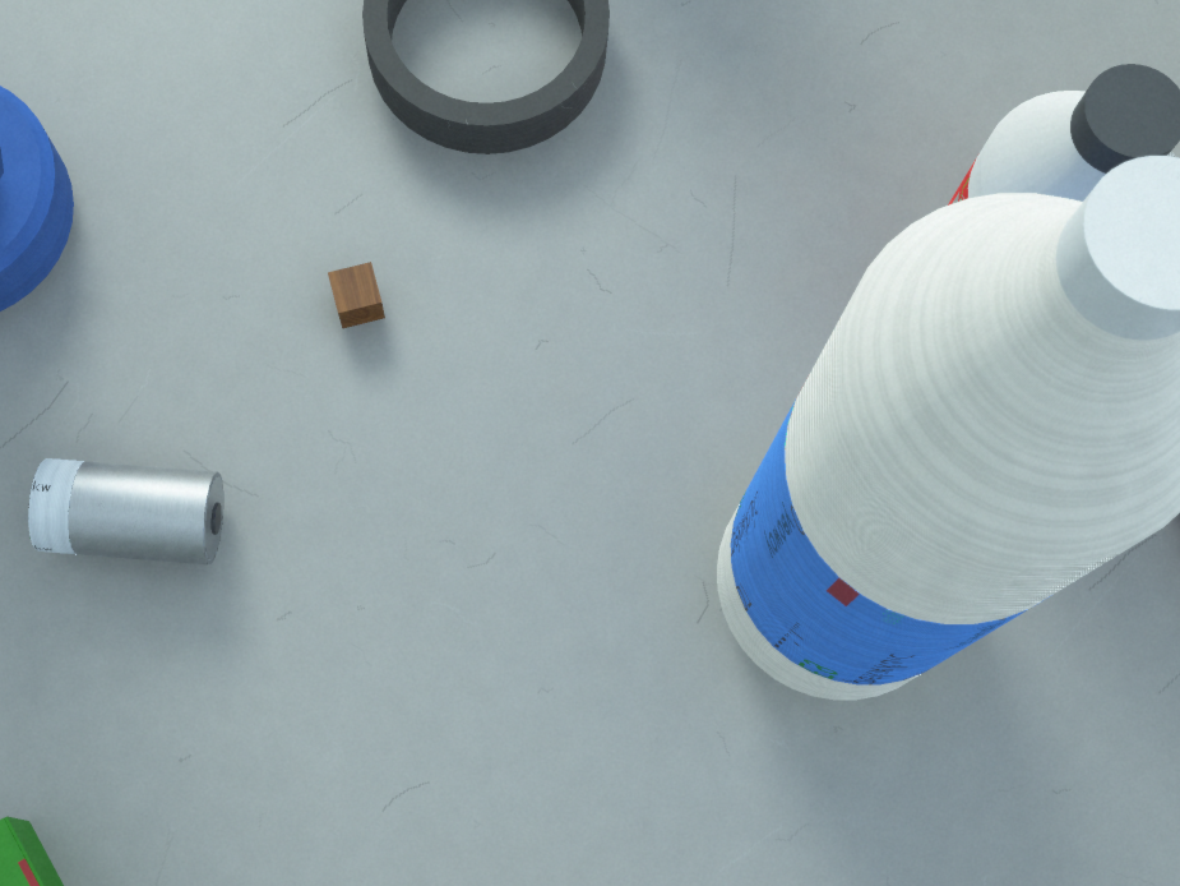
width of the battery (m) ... 0.032
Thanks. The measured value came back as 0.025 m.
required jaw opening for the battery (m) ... 0.025
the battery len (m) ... 0.051
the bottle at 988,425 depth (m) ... 0.266
